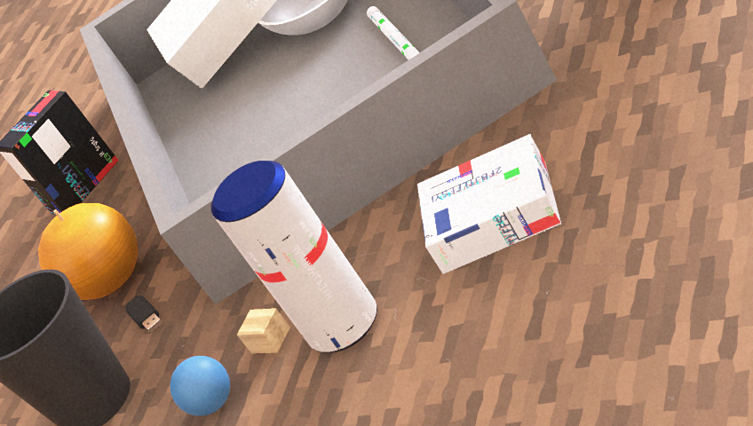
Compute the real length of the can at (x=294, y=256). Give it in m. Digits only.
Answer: 0.139
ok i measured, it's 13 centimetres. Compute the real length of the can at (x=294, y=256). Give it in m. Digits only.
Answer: 0.13
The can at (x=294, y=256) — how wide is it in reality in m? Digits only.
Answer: 0.049
